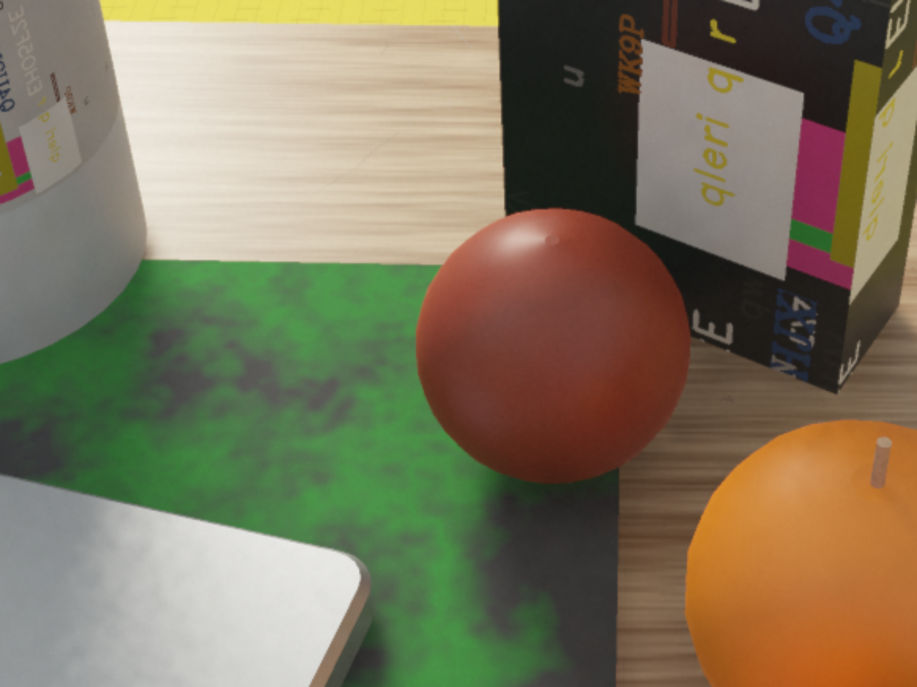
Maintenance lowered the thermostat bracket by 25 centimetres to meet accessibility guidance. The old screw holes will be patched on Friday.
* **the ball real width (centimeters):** 5.5
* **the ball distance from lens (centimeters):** 33.2
